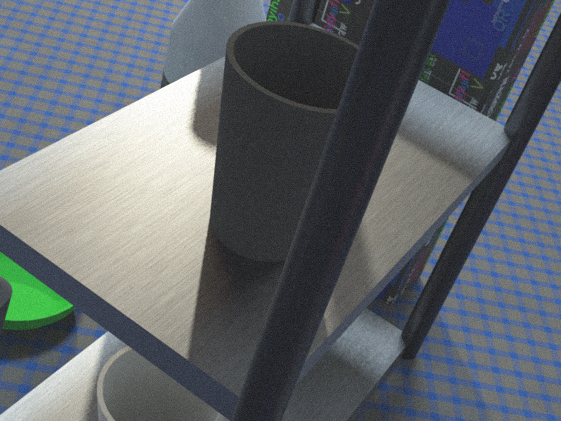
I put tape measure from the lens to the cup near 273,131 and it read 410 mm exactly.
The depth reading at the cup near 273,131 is 410 mm.
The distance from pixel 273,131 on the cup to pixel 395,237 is 145 mm.
